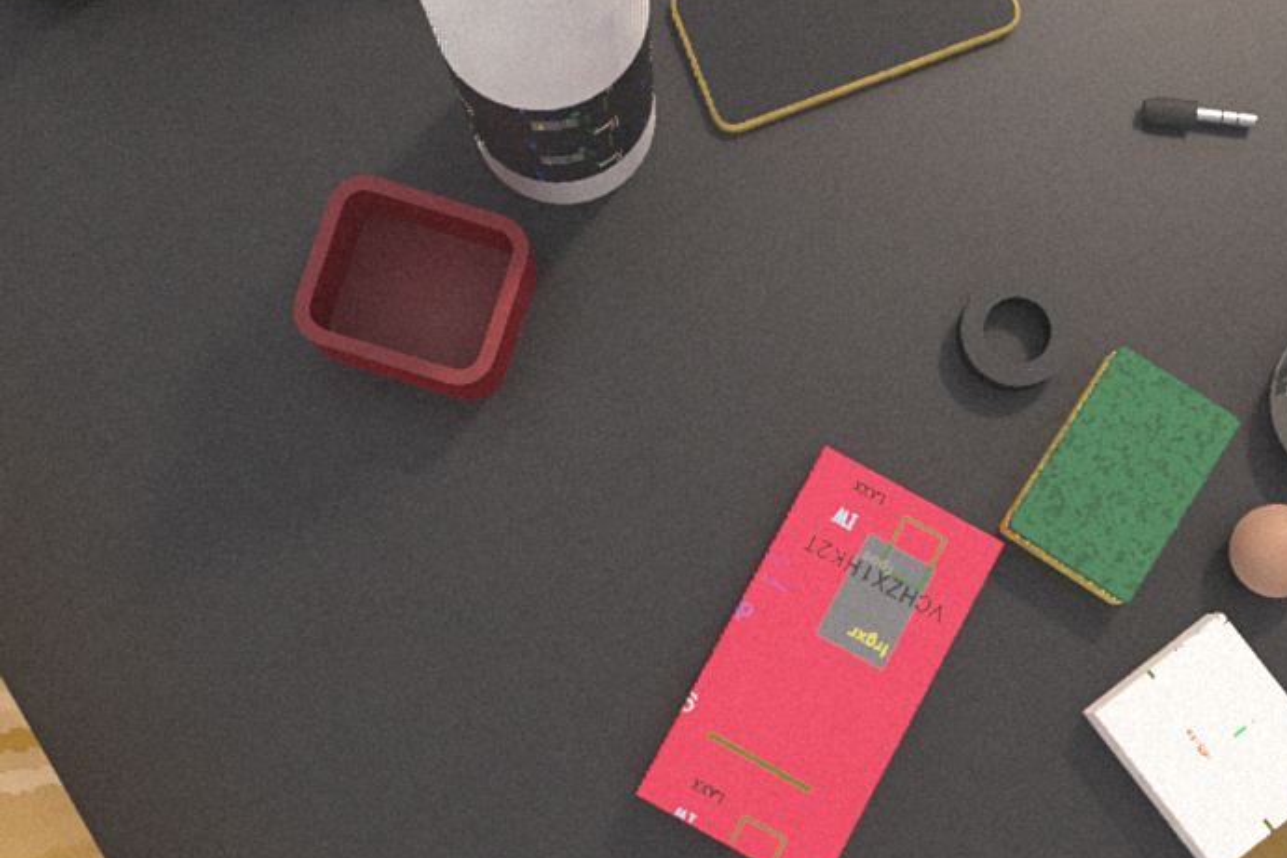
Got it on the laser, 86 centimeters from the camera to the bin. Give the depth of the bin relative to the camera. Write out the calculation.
Depth ≈ 86.0 cm (from the question)
So the depth is 86.0 cm.
